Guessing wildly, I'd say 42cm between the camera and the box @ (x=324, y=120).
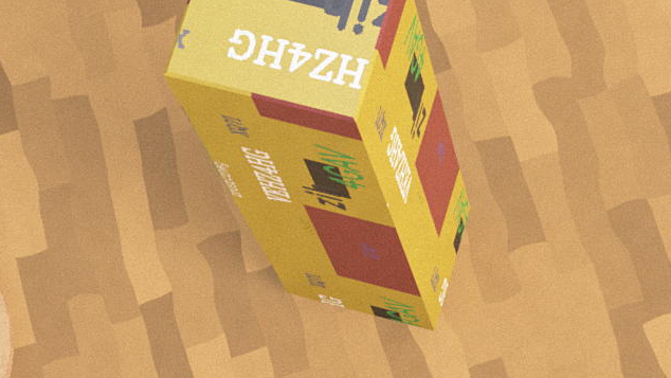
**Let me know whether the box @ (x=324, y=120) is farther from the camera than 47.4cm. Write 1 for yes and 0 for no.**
1

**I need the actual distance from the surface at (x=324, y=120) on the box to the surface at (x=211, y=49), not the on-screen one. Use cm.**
3cm.

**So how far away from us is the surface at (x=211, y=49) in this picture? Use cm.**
58.6cm.

